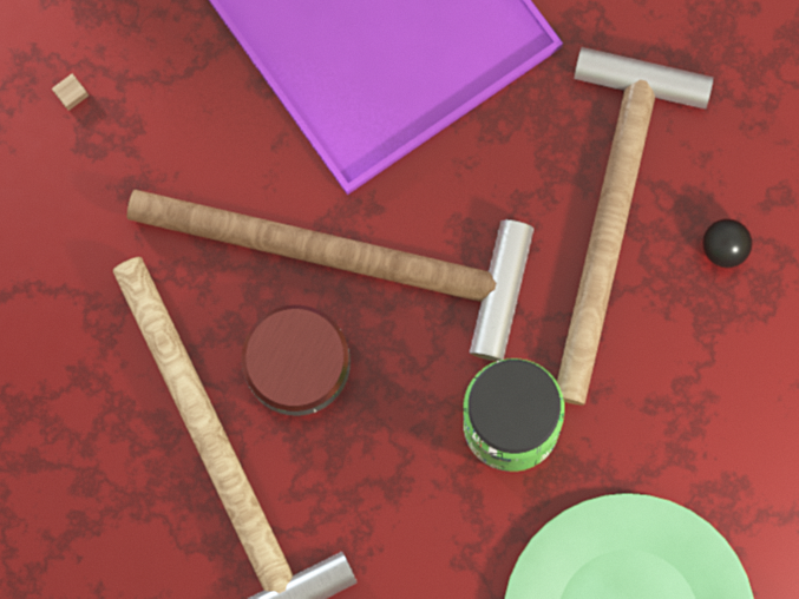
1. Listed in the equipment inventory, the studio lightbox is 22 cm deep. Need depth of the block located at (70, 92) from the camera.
208 cm
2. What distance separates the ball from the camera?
202 cm
